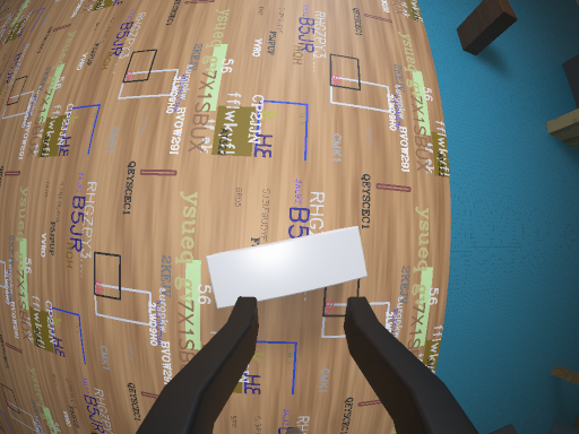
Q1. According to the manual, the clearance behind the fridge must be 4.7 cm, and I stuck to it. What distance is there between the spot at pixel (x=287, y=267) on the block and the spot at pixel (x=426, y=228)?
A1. 14.9 cm

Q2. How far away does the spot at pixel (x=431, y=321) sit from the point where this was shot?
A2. 23.6 cm

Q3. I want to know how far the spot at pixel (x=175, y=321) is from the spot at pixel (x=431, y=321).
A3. 24.4 cm

